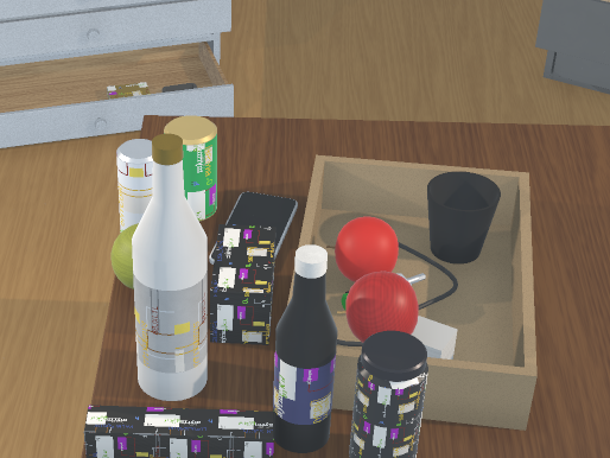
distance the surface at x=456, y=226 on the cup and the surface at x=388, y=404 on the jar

Approx. 1.2 feet.

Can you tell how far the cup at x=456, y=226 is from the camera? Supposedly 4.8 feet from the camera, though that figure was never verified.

Approx. 5.2 feet.

